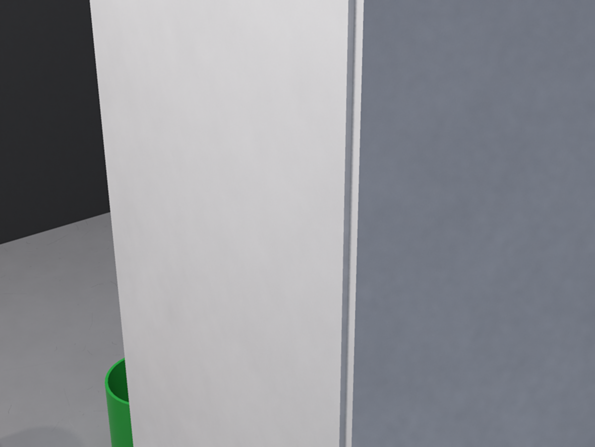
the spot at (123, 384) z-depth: 118.5 cm
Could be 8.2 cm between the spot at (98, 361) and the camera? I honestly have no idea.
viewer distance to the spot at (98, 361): 132.4 cm
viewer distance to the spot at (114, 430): 114.7 cm
